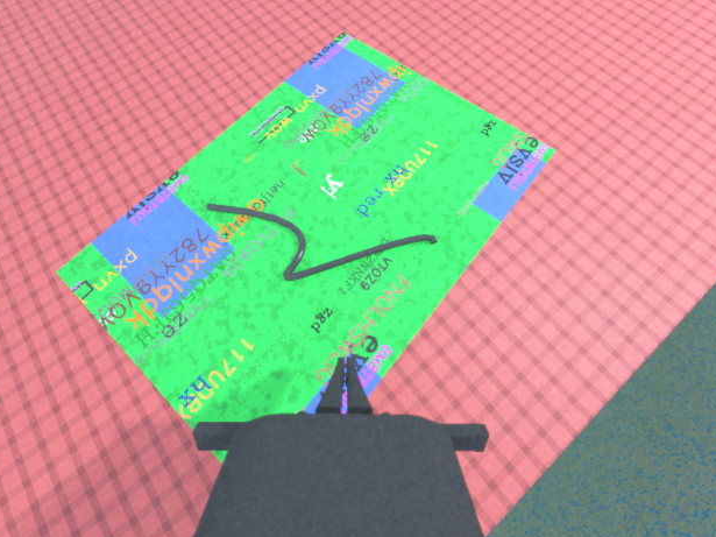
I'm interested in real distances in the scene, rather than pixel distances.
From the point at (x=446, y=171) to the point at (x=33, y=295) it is 37 centimetres.
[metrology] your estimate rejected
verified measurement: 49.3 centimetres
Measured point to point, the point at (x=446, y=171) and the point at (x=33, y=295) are 49.3 centimetres apart.
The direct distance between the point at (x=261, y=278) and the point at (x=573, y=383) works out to 32.9 centimetres.
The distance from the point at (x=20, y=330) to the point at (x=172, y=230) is 18.4 centimetres.
